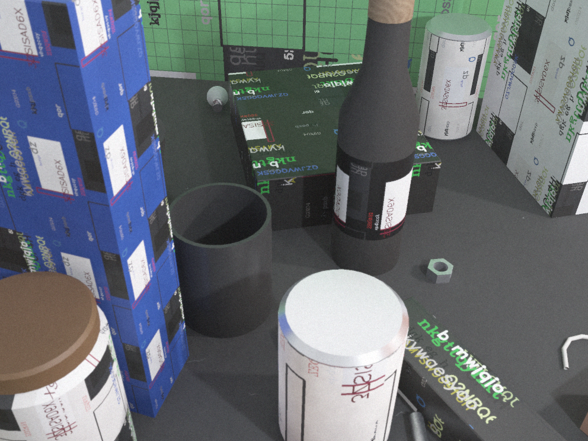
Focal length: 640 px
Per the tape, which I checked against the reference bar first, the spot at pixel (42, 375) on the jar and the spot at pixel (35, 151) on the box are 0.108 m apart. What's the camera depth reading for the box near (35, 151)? 0.311 m.
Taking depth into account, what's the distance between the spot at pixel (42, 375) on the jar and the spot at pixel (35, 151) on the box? I get 0.108 m.
